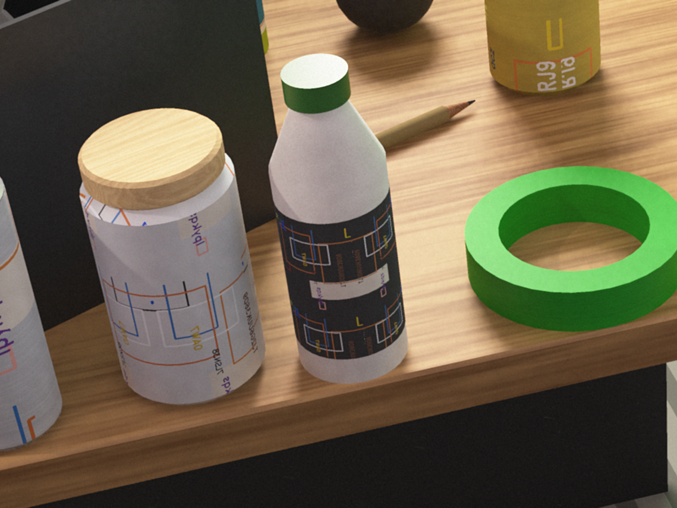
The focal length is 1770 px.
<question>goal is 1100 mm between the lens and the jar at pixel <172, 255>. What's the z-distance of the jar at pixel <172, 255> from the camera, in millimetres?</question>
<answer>about 793 mm</answer>
